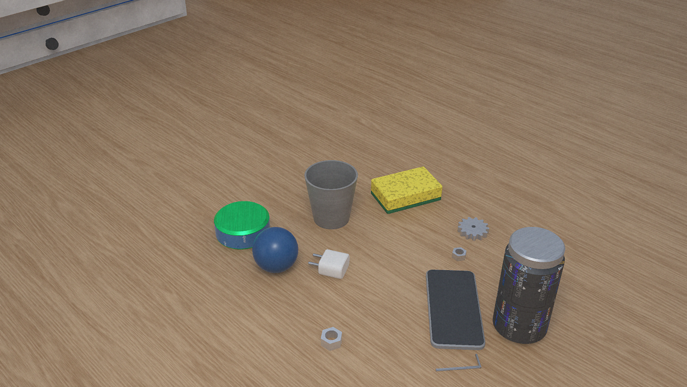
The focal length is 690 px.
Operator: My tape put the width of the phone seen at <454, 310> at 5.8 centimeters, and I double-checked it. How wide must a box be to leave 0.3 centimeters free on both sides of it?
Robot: 6.4 centimeters.
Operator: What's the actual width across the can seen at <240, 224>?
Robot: 6.8 centimeters.
